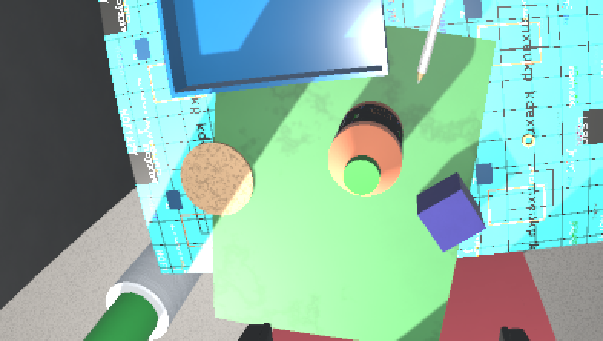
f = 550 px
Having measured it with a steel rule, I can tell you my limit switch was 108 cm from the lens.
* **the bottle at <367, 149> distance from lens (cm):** 45.6
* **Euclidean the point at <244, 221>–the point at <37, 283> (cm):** 127.7
